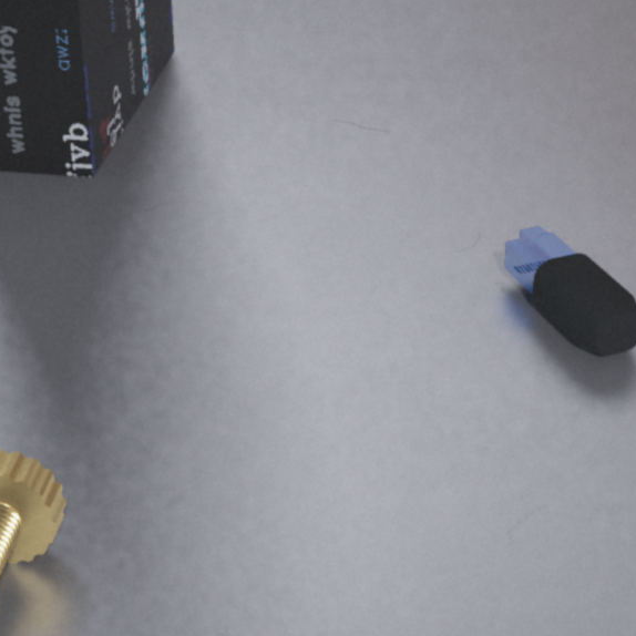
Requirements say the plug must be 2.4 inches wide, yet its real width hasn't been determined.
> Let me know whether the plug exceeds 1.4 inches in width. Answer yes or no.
no
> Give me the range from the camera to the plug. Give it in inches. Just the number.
14
